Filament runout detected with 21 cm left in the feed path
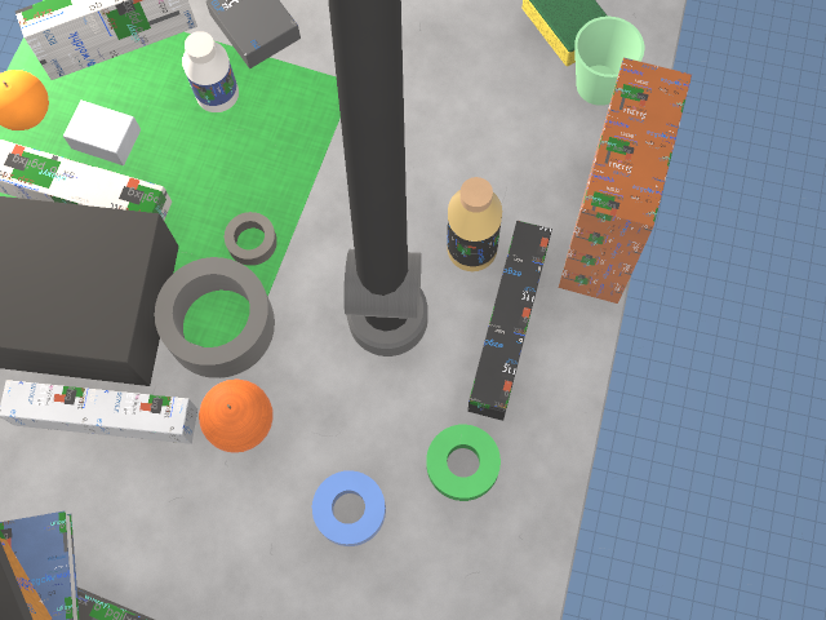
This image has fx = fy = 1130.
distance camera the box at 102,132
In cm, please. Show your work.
Real size ≈ 6.8 cm
Edge pixels: (70, 122), (133, 143)
Size in the image = sqrt((133 - 70)^2 + (143 - 122)^2) = 66 px
Distance from the camera = focal length * real size / size in the image = 1130 * 6.8 / 66 = 116.4 cm
